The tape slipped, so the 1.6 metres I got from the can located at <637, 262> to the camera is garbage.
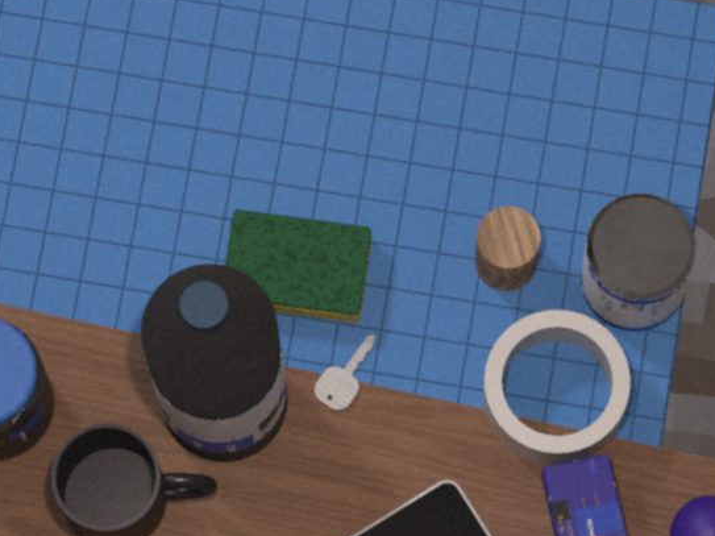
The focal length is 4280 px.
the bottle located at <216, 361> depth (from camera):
2.7 metres
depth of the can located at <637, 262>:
2.9 metres
